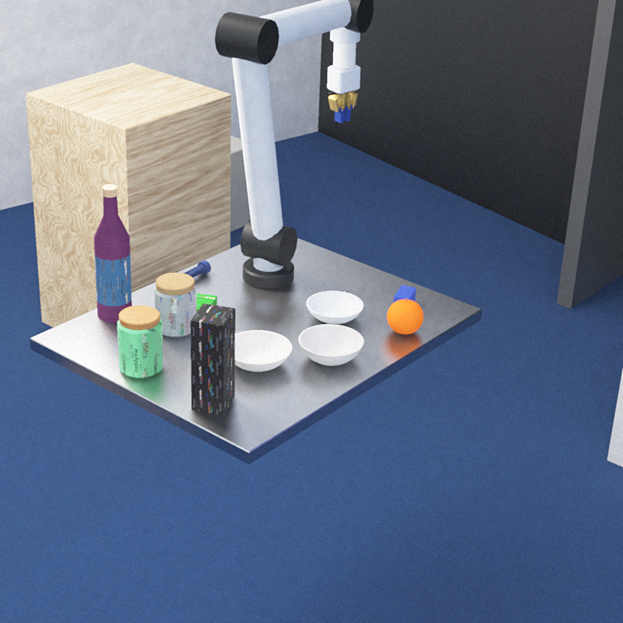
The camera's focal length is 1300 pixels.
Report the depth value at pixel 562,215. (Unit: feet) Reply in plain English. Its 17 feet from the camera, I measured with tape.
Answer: The camera is 17 feet from pixel 562,215.
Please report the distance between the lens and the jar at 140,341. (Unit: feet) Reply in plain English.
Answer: The depth is 8.3 feet.
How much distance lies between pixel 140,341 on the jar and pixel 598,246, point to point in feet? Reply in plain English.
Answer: It comes to 8.5 feet.
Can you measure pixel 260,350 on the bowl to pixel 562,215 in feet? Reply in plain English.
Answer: 9.1 feet
